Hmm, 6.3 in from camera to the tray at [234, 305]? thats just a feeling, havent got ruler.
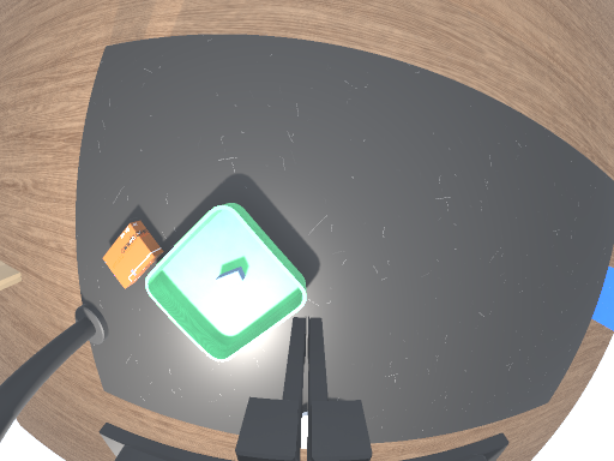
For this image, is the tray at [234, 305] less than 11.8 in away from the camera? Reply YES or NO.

NO

